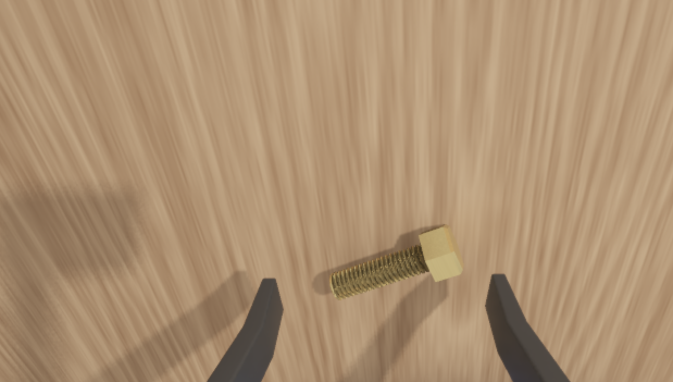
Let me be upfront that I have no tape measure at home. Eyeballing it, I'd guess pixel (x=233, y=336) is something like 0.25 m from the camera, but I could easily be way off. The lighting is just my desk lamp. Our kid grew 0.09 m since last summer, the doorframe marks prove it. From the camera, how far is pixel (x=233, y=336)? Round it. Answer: Looks like 0.21 m.
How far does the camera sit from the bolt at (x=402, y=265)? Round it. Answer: 0.16 m.
